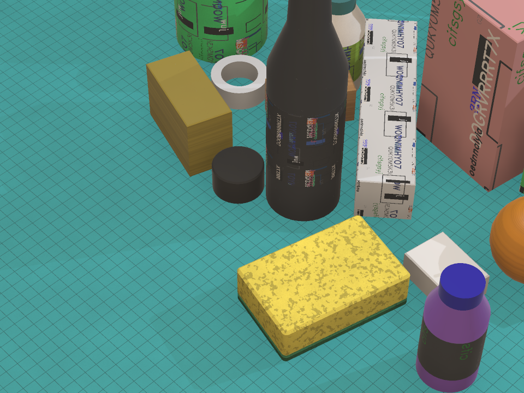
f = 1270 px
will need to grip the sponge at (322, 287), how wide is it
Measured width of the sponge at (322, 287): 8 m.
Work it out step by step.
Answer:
8 m can't be right, so I'll go by the picture.
Depth ≈ 93.9 cm
Edges: (301, 240), (346, 331)
Apparent size = √((346 − 301)² + (331 − 240)²) = 102 px
Real size = depth × apparent size / focal length = 93.9 × 102 / 1270 = 7.5 cm
